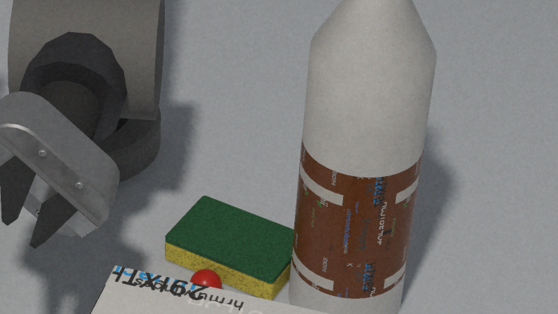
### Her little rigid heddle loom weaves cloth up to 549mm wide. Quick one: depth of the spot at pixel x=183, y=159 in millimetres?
1359

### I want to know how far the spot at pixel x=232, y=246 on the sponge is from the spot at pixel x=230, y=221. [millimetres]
32

